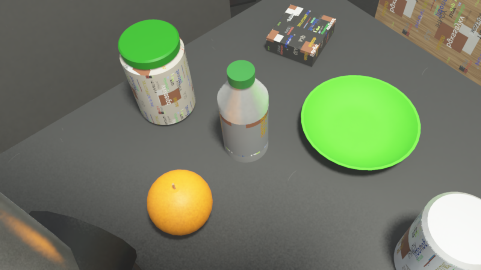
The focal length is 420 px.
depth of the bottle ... 467 mm
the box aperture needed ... 82 mm
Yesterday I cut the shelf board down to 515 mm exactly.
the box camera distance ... 637 mm
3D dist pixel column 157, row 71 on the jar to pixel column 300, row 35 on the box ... 244 mm
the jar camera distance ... 501 mm
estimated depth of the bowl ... 573 mm
